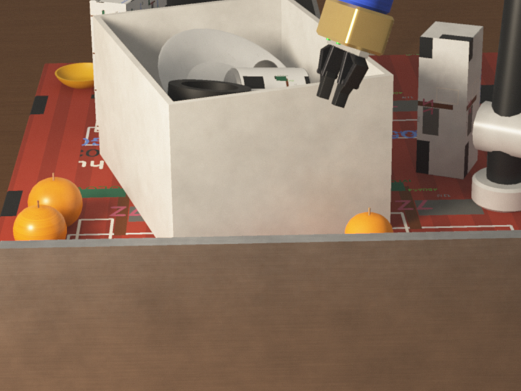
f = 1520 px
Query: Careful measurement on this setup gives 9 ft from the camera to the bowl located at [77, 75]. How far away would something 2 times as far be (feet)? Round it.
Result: 18
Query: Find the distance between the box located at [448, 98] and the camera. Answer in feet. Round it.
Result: 7
